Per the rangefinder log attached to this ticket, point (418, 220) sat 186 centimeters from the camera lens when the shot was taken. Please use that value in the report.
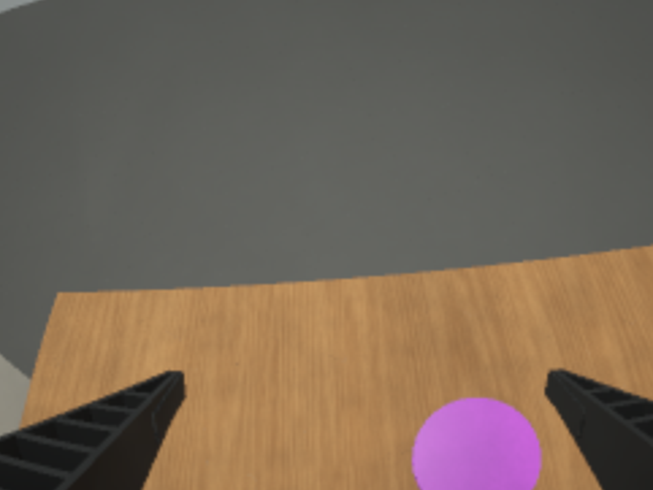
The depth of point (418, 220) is 186 centimeters.
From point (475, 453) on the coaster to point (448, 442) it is 2.8 centimeters.
